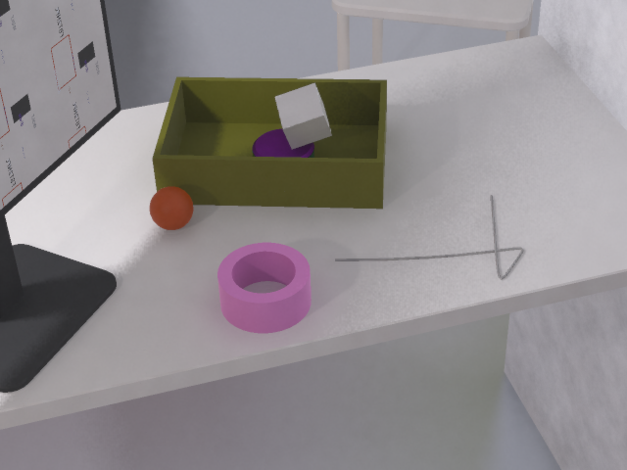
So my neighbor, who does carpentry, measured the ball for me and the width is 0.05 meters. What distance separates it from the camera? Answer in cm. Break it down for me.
Physical size ≈ 5.0 cm (given)
Edges: (156, 193), (186, 223)
Apparent size = √((186 - 156)² + (223 - 193)²) = 42 px
Focal length ≈ 1220 px
Depth = focal length · physical size / apparent size = 1220 · 5.0 / 42 = 145.2 cm
